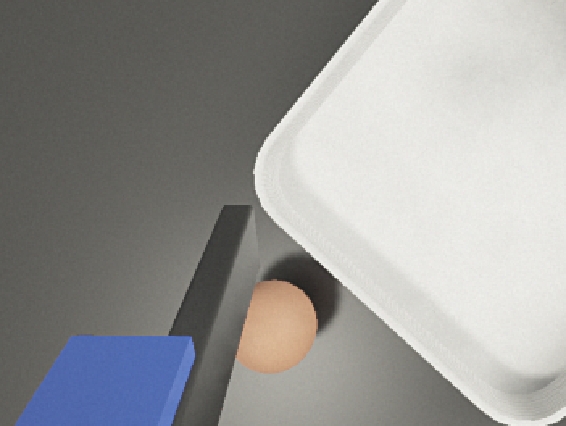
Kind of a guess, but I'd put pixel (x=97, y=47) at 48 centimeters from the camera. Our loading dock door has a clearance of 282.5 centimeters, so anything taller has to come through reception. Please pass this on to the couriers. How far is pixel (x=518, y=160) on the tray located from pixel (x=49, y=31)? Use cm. 23.8 centimeters
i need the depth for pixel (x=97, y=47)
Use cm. 27.5 centimeters
